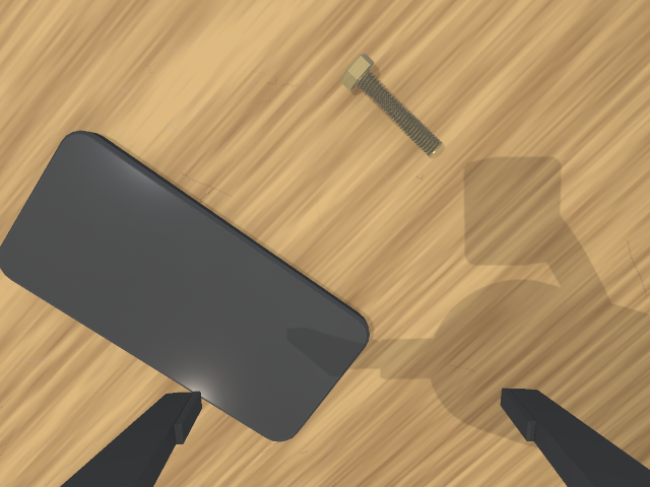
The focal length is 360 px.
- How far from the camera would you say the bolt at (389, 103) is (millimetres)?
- 143 millimetres.
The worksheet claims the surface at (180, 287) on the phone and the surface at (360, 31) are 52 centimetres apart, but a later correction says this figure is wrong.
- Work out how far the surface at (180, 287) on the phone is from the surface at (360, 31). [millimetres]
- 129 millimetres.
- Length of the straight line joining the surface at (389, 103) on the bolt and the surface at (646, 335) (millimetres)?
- 161 millimetres.
